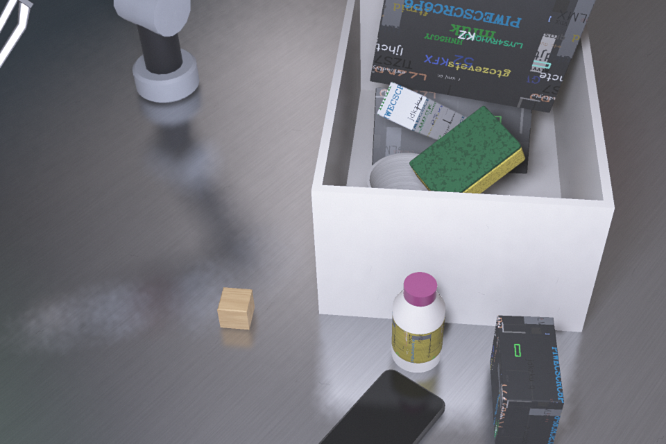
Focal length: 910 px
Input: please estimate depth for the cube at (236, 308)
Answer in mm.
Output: The camera is 885 millimeters from the cube at (236, 308).
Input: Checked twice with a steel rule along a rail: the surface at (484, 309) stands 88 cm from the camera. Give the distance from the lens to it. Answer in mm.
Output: Depth: 880 millimeters.
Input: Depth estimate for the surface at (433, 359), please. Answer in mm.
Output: It's 851 millimeters away.
